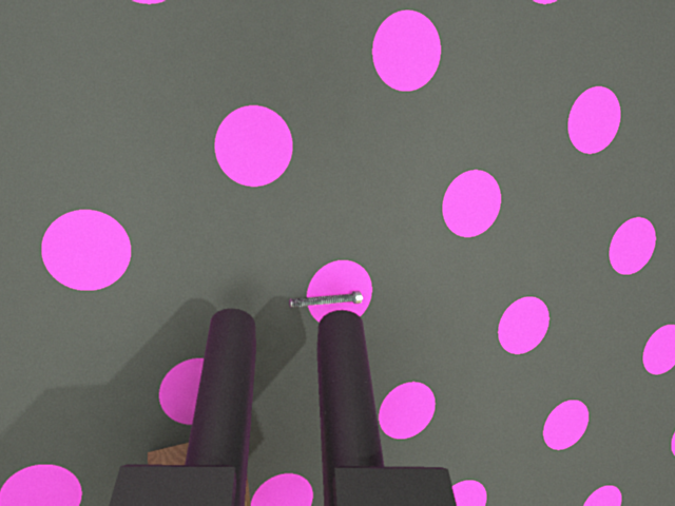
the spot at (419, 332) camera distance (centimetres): 19.4
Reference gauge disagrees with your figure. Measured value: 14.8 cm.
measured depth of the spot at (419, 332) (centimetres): 14.8
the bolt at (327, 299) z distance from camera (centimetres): 13.2
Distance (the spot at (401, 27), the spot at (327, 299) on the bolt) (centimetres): 6.9
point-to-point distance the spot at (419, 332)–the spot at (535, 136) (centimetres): 6.3
